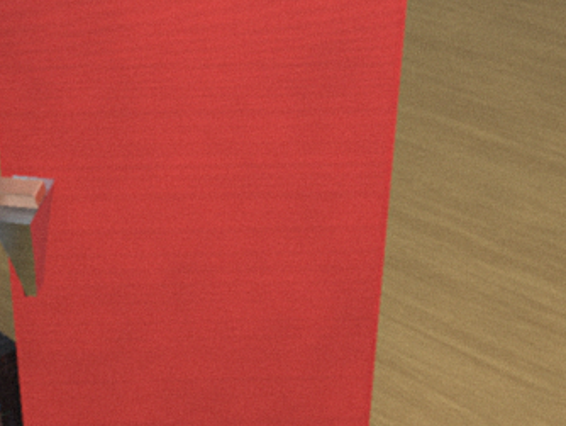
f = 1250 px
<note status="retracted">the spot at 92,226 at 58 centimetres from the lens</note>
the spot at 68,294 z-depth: 51 centimetres
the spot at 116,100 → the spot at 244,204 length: 7 centimetres
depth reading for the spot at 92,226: 50 centimetres
